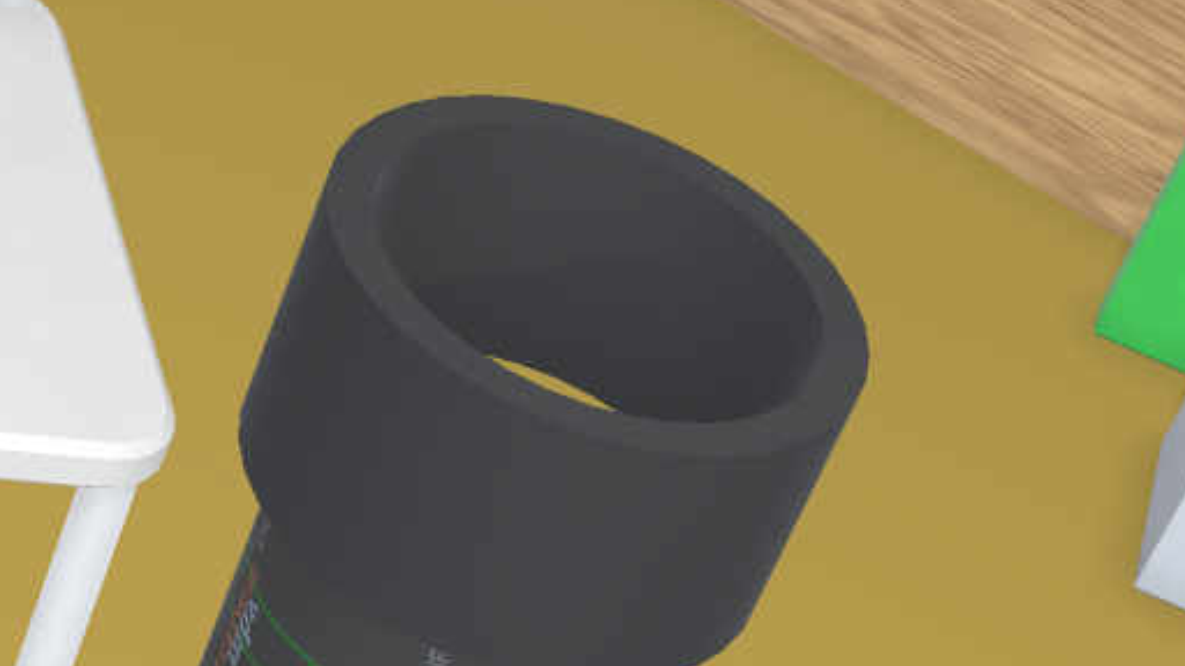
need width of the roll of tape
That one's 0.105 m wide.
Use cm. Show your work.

True size = 10.5 cm, as given
Answer: 10.5 cm
